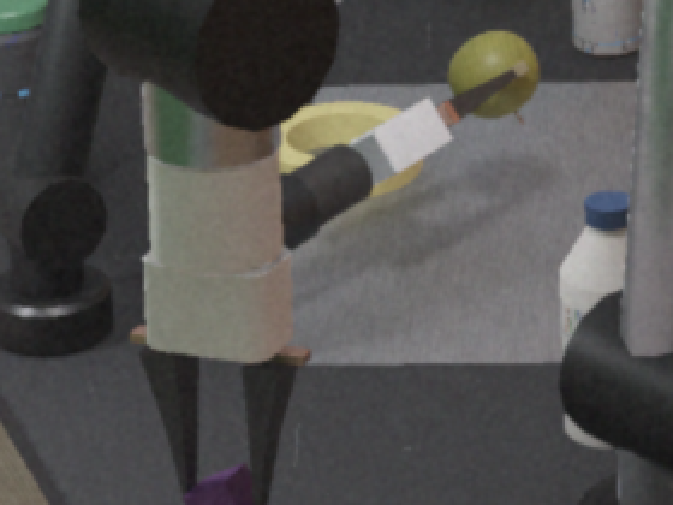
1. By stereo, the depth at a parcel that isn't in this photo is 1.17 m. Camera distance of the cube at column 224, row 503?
Approximately 2.5 m
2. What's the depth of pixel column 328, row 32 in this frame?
Approximately 2.4 m
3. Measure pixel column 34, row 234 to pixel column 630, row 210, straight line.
Approximately 0.49 m
